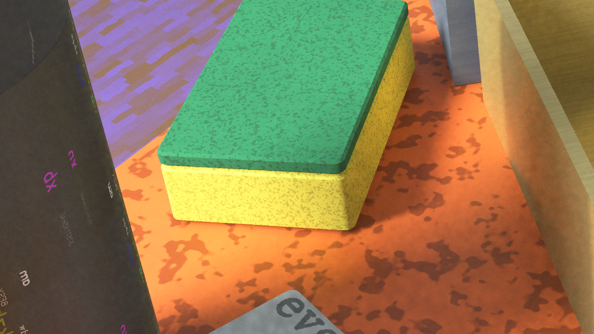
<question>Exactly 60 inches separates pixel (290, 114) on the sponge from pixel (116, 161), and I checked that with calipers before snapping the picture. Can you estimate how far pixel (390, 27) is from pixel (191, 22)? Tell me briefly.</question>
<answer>It comes to 69.4 inches.</answer>
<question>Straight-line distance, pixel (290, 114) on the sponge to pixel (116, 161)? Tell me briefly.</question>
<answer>Straight line: 60 inches.</answer>
